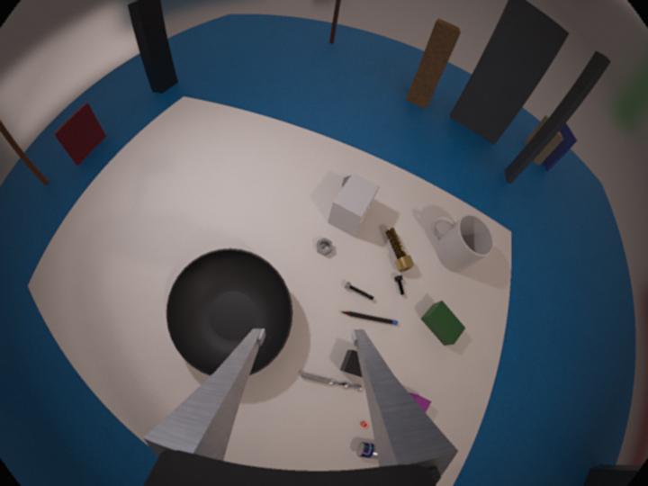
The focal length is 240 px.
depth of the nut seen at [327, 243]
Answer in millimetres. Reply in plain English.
418 mm.

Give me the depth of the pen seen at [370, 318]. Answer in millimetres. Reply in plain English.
Maybe 367 mm.

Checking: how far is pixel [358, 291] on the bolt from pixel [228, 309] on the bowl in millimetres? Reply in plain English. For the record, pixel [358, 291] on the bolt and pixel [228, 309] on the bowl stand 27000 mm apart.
I think there's been a mix-up: it looks like 211 mm, not 27000 mm.

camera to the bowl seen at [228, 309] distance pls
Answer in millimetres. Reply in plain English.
It's 350 mm away.

